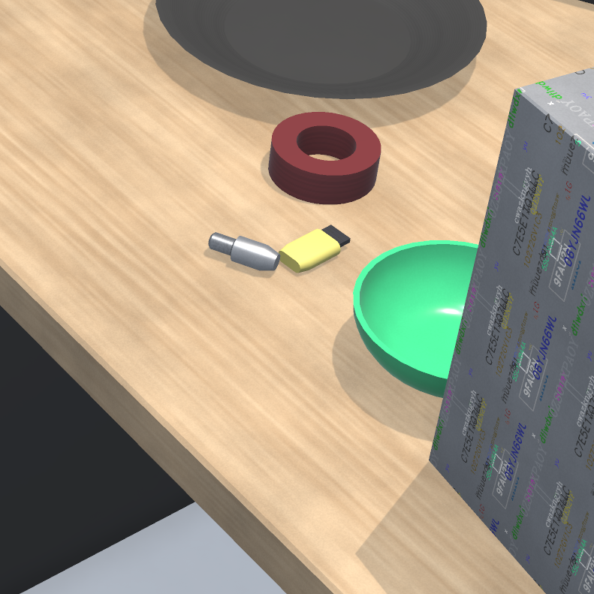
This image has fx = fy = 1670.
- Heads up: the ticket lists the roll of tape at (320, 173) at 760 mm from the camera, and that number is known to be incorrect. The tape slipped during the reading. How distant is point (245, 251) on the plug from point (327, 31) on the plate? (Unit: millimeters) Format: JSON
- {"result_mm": 230}
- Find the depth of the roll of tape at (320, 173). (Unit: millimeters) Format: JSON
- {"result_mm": 865}
